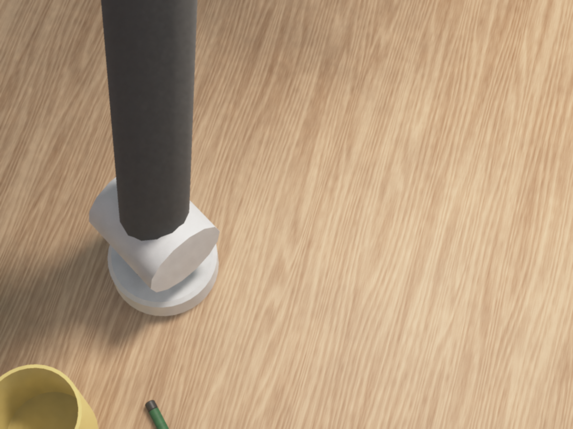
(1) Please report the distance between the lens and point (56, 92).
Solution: 1143 millimeters
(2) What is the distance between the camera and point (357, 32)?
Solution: 1174 millimeters
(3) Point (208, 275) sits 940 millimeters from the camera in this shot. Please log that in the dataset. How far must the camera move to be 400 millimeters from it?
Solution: 540 millimeters
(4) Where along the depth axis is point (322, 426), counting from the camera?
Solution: 919 millimeters
